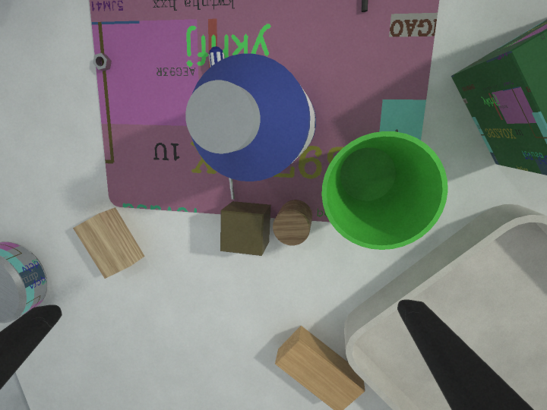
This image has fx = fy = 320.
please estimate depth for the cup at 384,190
The distance between the lens and the cup at 384,190 is 27.8 centimeters.
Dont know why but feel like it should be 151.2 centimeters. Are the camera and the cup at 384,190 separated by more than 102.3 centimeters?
no
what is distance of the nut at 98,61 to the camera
The depth of the nut at 98,61 is 29.5 centimeters.
